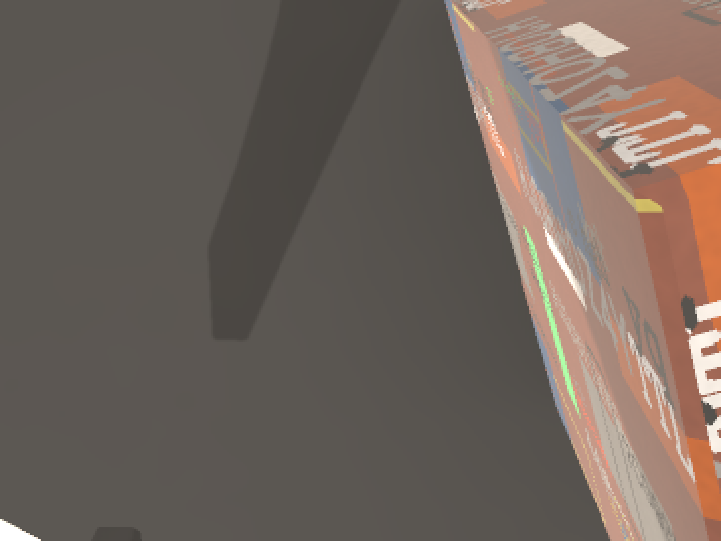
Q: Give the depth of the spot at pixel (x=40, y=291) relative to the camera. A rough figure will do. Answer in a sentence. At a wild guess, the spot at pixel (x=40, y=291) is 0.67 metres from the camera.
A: That's 0.13 metres.
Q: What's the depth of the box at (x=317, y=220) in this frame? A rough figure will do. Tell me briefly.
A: Around 0.13 metres.
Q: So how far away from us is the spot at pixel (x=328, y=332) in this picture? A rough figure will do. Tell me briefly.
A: Approximately 0.14 metres.
